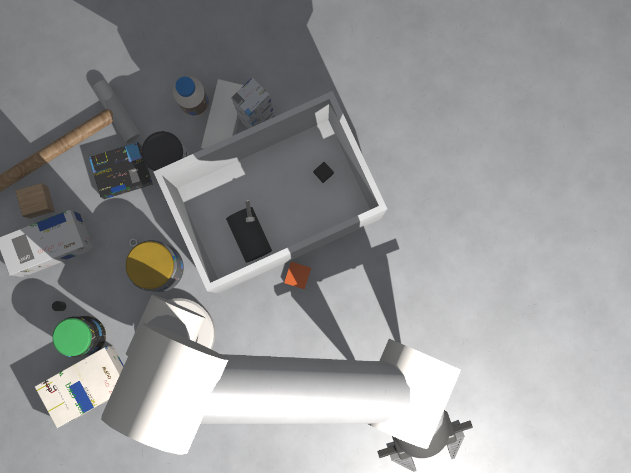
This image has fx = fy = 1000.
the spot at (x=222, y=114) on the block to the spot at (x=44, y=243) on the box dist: 0.36 m
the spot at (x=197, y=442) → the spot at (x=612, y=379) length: 0.7 m
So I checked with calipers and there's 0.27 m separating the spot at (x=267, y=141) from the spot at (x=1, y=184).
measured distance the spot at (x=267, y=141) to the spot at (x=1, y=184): 0.27 m
